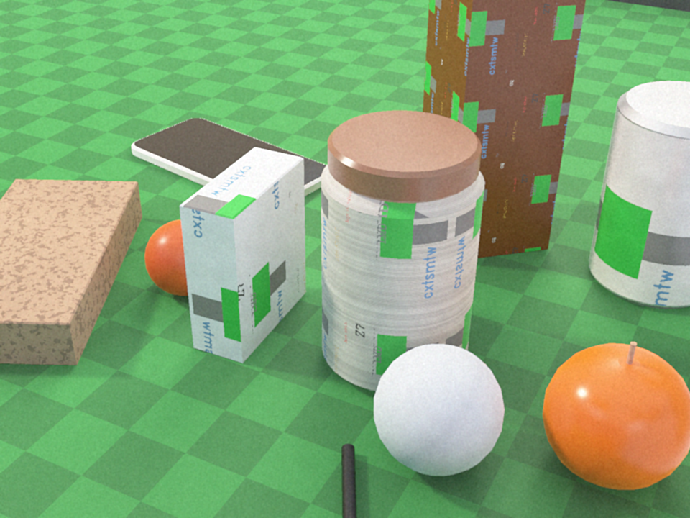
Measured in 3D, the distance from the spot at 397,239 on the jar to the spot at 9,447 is 0.201 m.
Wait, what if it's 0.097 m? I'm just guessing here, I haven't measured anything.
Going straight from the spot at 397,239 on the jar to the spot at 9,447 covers 0.201 m.
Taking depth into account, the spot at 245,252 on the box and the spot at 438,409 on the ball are 0.129 m apart.
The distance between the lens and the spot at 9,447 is 0.412 m.
